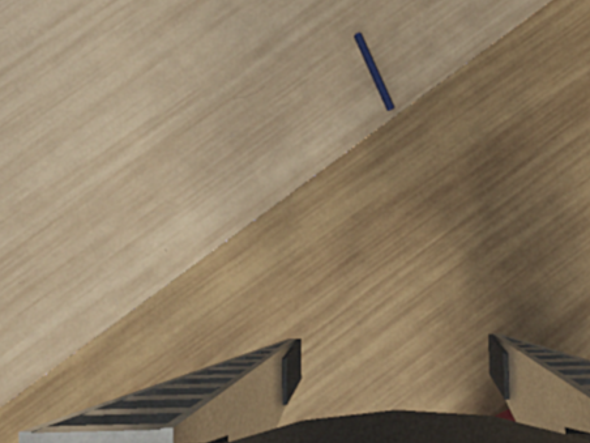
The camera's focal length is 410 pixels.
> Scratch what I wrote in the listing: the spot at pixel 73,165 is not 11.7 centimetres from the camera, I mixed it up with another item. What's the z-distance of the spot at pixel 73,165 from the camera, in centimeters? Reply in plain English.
In camera coordinates, the spot at pixel 73,165 has a depth of 22.1 centimetres.
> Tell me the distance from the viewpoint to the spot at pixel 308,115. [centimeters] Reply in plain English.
The spot at pixel 308,115 sits 19.8 centimetres from the camera.
